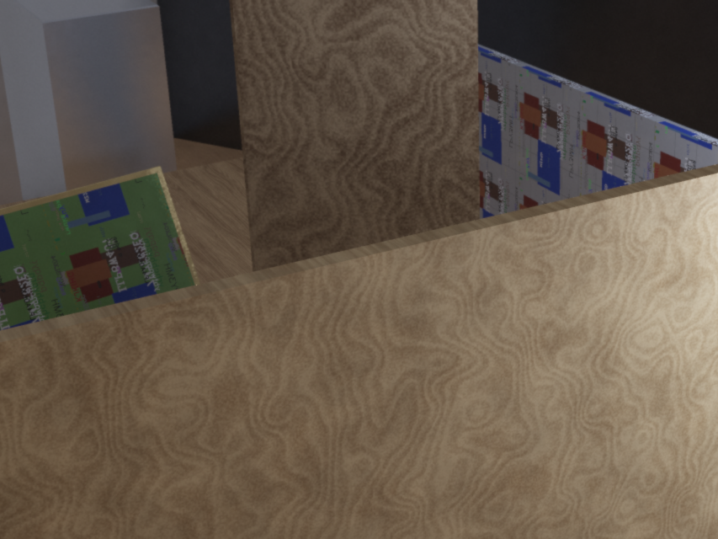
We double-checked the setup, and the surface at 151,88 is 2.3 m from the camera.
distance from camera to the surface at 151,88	2.3 m
